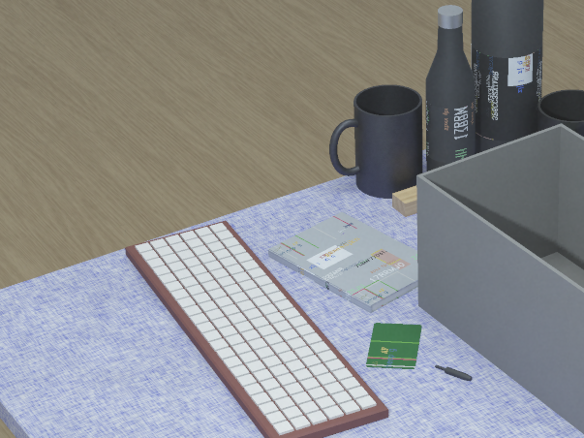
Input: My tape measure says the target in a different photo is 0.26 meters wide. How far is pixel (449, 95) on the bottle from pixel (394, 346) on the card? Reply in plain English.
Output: Roughly 0.37 meters in a straight line.
